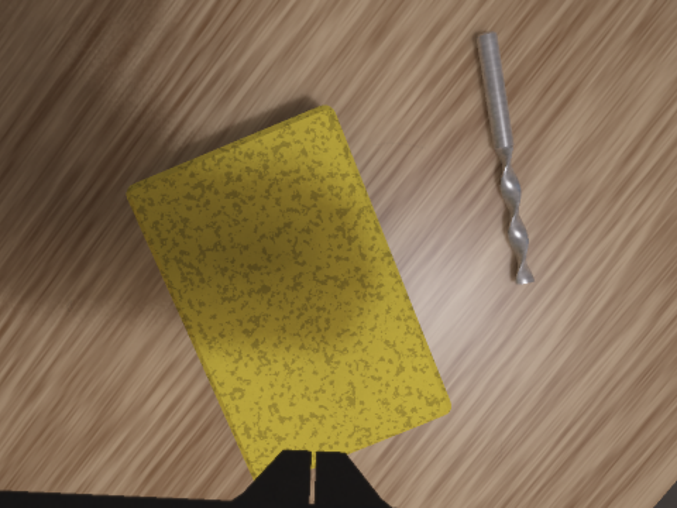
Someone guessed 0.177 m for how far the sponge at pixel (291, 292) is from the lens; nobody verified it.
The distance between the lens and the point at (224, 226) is 0.205 m.
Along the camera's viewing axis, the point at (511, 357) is 0.244 m out.
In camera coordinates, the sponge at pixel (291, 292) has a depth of 0.209 m.
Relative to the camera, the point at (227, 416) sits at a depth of 0.214 m.
